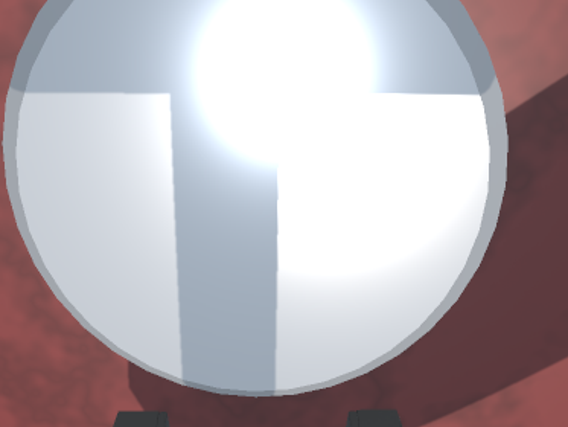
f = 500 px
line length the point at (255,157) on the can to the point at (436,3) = 3cm
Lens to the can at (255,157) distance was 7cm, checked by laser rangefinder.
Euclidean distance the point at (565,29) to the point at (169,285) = 16cm
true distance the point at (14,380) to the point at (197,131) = 19.2cm
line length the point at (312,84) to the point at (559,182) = 15cm
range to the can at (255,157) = 7cm
